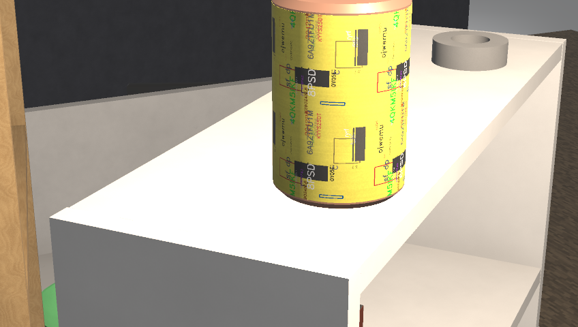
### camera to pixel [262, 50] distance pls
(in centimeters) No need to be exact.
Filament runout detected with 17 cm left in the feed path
462 cm

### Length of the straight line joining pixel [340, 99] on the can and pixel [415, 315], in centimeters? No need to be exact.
42 cm

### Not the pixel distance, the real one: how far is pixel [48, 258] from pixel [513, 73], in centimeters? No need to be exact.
94 cm

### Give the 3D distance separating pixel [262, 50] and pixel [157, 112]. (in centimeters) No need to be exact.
309 cm

